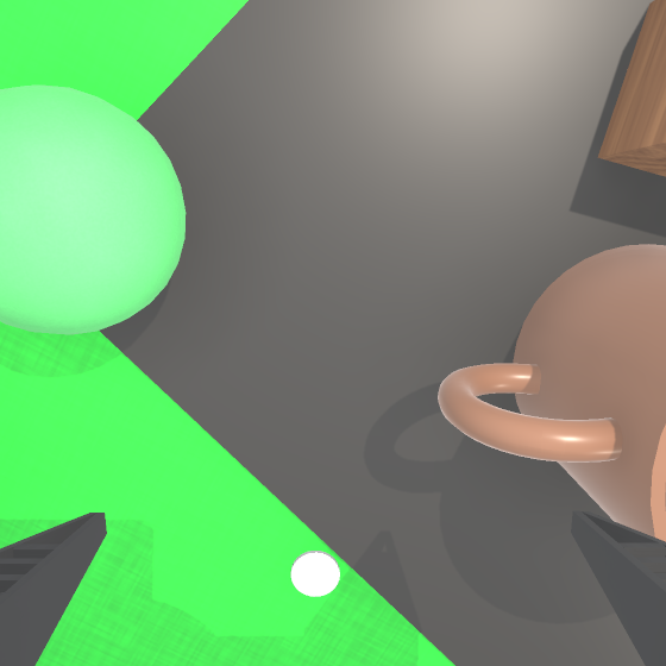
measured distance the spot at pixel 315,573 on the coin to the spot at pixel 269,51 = 19 centimeters.
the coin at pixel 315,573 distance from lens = 23 centimeters.
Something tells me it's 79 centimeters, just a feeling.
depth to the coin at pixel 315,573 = 23 centimeters.
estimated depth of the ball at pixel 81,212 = 14 centimeters.
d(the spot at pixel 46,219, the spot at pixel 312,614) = 18 centimeters.
